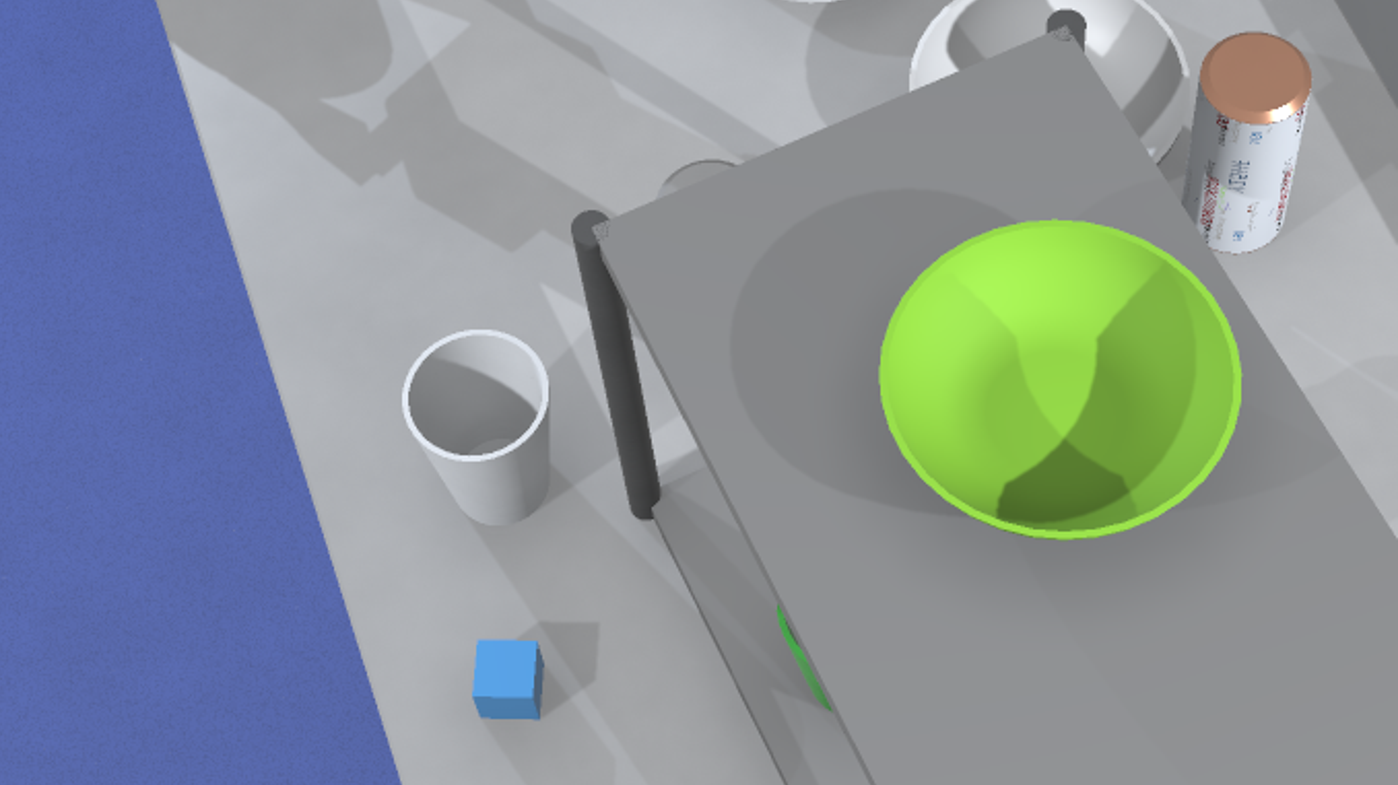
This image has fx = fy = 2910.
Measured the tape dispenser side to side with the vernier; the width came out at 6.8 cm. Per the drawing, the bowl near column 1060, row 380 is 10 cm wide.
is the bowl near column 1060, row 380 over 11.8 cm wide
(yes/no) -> No.
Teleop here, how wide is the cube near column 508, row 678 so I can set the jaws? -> 2.3 cm.
